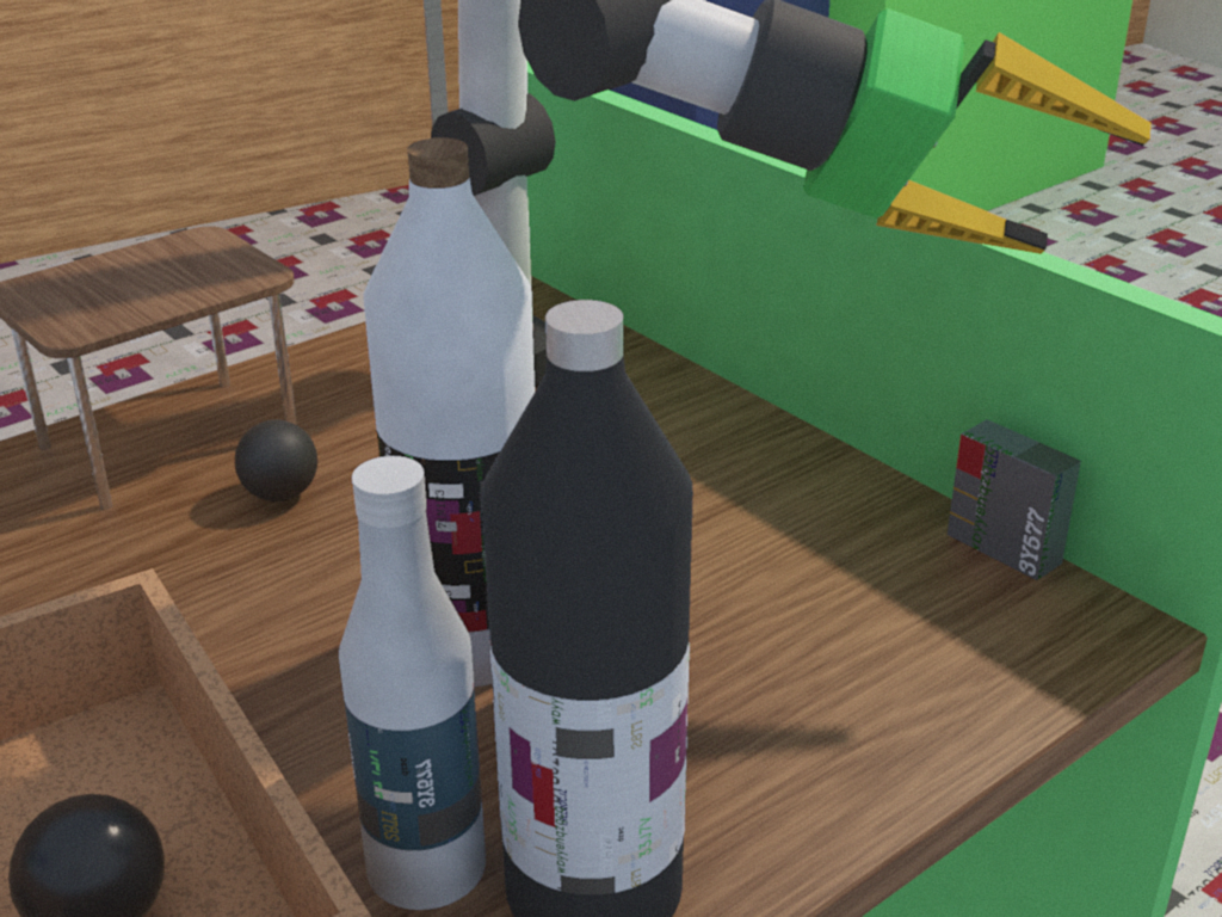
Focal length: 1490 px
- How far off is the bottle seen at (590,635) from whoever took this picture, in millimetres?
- around 603 millimeters
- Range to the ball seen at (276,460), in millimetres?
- around 1003 millimeters
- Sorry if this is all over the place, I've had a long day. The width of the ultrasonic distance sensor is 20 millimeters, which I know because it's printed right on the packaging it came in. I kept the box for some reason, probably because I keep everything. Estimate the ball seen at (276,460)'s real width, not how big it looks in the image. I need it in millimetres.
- around 55 millimeters
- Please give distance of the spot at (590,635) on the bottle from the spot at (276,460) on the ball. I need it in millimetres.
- around 461 millimeters
